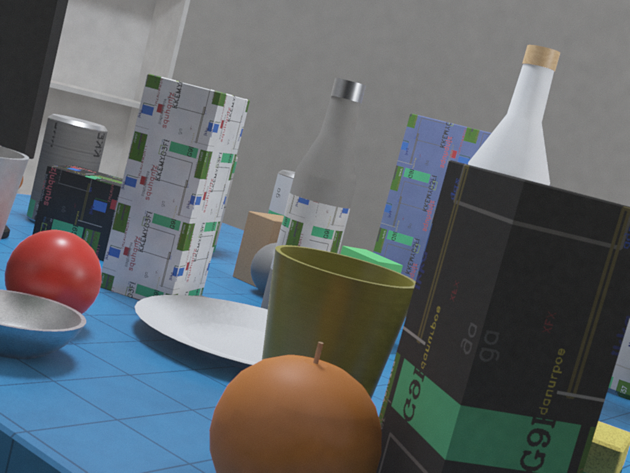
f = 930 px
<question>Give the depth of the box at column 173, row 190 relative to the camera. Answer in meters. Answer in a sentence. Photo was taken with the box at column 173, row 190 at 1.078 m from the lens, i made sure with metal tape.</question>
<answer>Seen from the camera, the box at column 173, row 190 lies at a depth of 1.078 m.</answer>
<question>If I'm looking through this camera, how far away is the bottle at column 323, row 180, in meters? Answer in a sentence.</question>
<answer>The camera sees the bottle at column 323, row 180 at a depth of 1.177 m.</answer>
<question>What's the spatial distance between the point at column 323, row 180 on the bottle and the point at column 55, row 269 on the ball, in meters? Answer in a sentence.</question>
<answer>A straight line from the point at column 323, row 180 on the bottle to the point at column 55, row 269 on the ball would be 0.415 m long.</answer>
